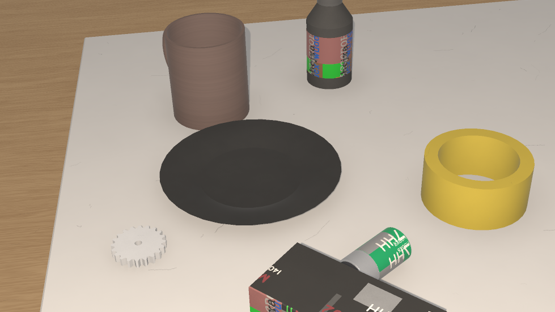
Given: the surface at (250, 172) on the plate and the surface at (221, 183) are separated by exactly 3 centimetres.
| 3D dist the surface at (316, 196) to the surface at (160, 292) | 16 centimetres. |
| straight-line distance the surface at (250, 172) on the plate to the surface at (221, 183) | 3 centimetres. |
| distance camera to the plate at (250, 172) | 76 centimetres. |
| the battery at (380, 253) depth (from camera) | 63 centimetres. |
